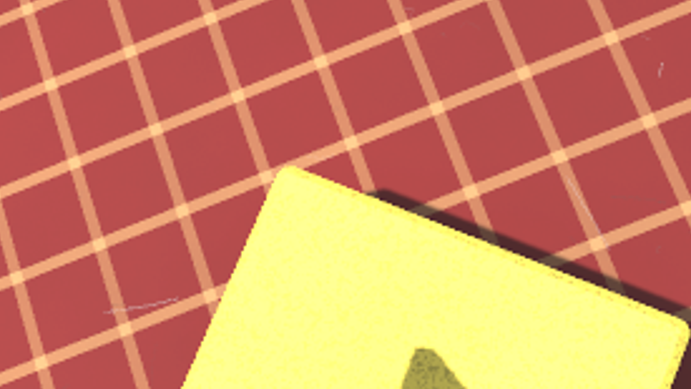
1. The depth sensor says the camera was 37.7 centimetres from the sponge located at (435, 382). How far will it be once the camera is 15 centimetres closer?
Going by the figure you gave, it's 22.7 centimetres.
